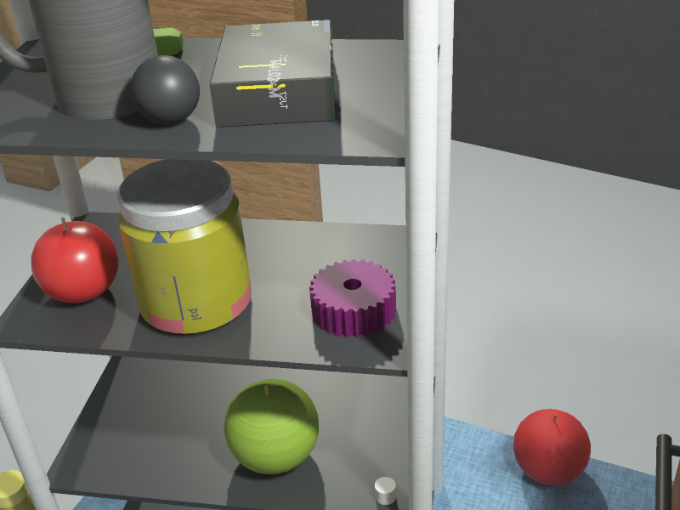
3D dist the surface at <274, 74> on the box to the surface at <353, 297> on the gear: 6 inches
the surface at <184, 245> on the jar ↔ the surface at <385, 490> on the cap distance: 10 inches
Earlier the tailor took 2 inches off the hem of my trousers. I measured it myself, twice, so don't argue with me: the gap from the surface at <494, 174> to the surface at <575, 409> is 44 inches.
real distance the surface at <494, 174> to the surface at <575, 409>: 44 inches
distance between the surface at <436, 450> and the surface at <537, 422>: 4 inches
